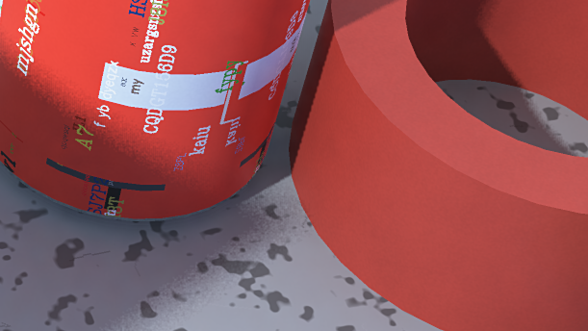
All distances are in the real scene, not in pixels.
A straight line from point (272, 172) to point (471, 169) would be 7 cm long.
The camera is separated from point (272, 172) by 52 cm.
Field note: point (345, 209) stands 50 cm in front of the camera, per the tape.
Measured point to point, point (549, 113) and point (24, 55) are 16 cm apart.
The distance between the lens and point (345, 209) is 50 cm.
